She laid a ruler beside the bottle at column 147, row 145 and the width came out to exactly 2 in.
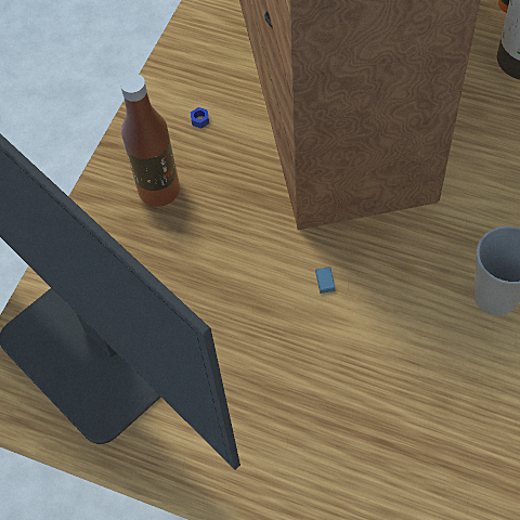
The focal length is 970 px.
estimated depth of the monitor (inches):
34
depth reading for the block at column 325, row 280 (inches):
45
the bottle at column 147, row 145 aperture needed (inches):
2
